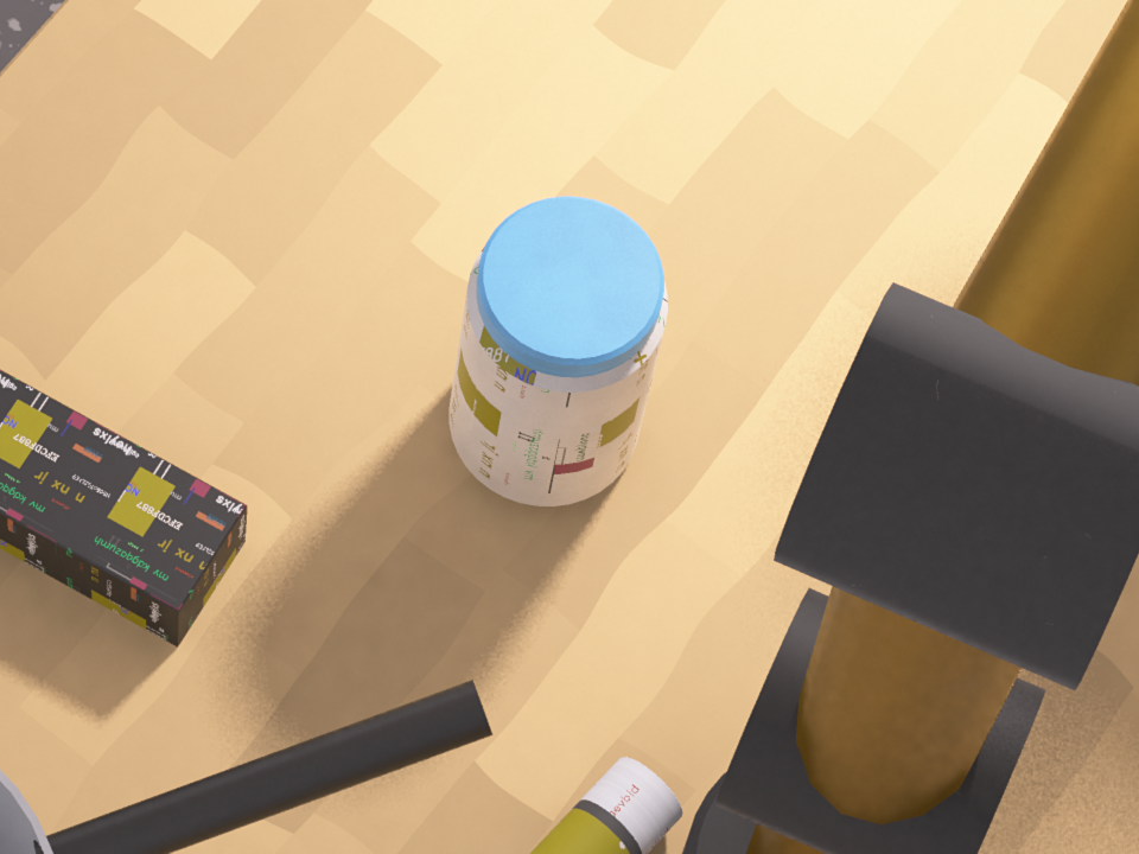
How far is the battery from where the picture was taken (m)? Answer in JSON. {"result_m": 1.89}
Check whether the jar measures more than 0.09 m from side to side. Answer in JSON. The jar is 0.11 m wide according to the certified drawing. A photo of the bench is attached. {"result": true}
